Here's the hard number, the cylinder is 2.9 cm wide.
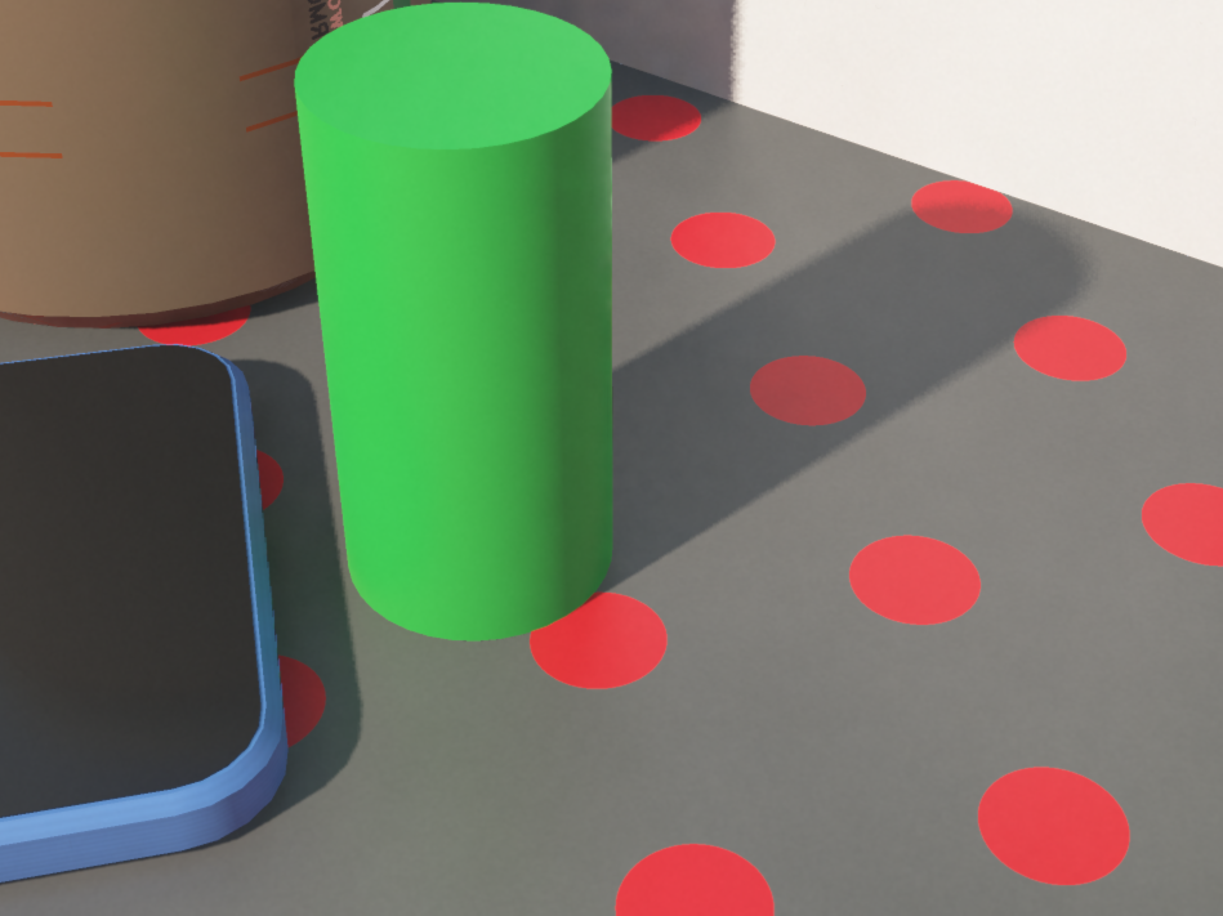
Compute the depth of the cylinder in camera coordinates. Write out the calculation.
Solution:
Physical span ≈ 2.9 cm (as stated)
Edges: (320, 322), (610, 321)
Span in pixels = √((610 − 320)² + (322 − 321)²) = 290 px
Focal length ≈ 1930 px
Distance = focal length × physical span ÷ span in pixels = 1930 × 2.9 ÷ 290 = 19.3 cm
